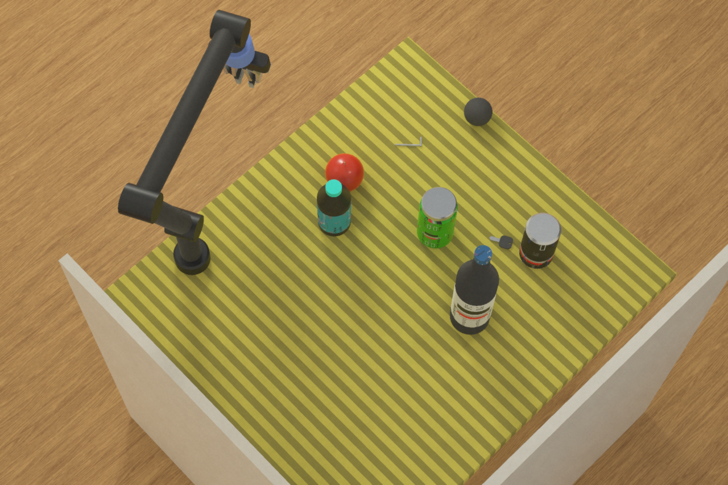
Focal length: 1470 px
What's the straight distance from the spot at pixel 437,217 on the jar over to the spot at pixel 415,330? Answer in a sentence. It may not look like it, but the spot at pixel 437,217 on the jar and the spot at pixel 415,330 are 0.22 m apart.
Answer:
Measured point to point, the spot at pixel 437,217 on the jar and the spot at pixel 415,330 are 0.22 m apart.
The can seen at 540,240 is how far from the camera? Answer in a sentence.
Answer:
Along the camera's viewing axis, the can seen at 540,240 is 2.69 m out.
